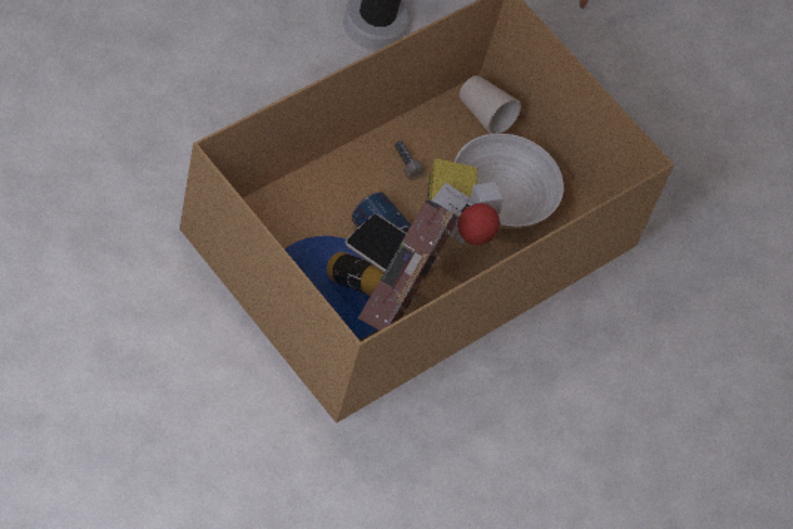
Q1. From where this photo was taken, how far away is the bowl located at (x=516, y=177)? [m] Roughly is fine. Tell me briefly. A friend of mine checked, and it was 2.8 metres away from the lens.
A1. The depth of the bowl located at (x=516, y=177) is 2.8 metres.

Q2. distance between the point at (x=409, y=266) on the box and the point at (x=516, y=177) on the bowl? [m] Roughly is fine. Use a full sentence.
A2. The direct distance between the point at (x=409, y=266) on the box and the point at (x=516, y=177) on the bowl works out to 0.3 metres.

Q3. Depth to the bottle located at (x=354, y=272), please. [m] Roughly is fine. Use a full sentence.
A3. Measured from the camera, the bottle located at (x=354, y=272) is 2.6 metres away.

